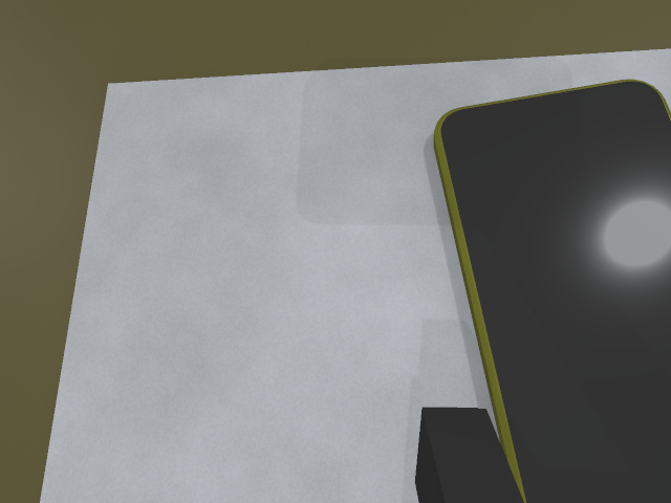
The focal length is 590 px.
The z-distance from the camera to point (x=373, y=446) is 16.3 centimetres.
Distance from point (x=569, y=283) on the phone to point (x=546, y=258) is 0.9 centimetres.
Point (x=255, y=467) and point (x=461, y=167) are 10.3 centimetres apart.
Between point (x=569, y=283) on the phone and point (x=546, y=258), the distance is 0.9 centimetres.
